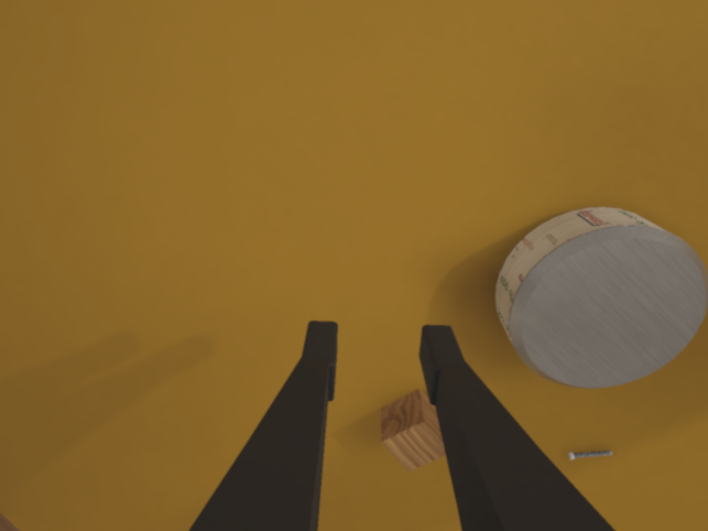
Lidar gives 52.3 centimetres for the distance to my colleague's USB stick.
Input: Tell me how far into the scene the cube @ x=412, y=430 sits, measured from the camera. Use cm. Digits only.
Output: 23.4
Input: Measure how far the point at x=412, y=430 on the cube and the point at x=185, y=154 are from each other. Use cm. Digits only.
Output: 18.5
